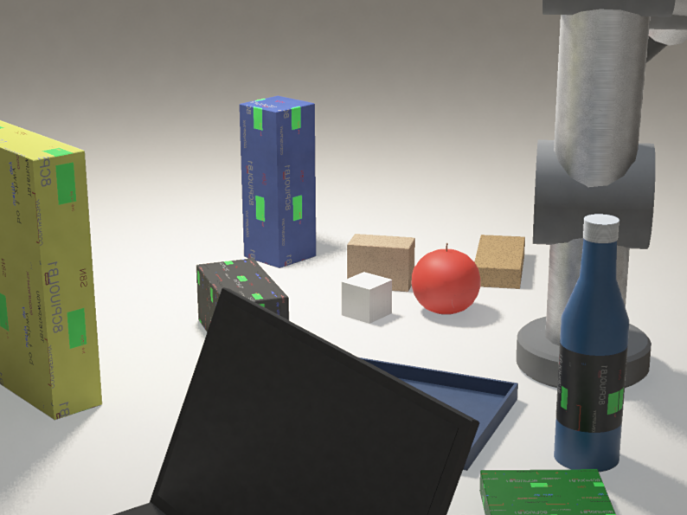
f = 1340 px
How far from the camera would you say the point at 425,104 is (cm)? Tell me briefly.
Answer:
Somewhere near 268.4cm.
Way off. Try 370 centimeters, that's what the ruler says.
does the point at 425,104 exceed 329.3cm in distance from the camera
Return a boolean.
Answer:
True
